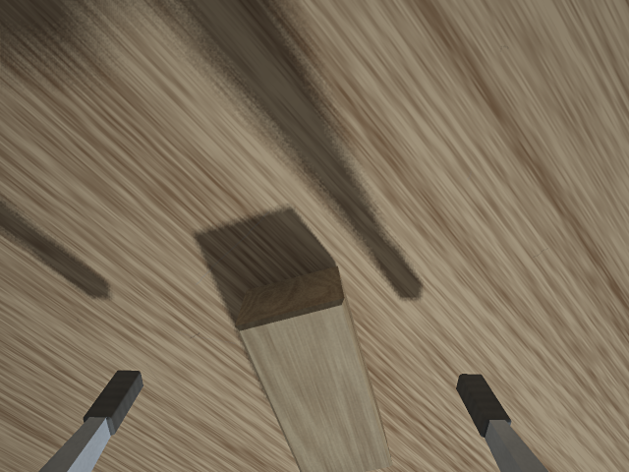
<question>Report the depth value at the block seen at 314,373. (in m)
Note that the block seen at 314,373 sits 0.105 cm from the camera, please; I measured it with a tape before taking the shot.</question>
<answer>Roughly 0.105 m. The 0.105 cm figure must have the wrong number or unit.</answer>
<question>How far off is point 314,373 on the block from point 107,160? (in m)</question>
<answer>0.093 m</answer>
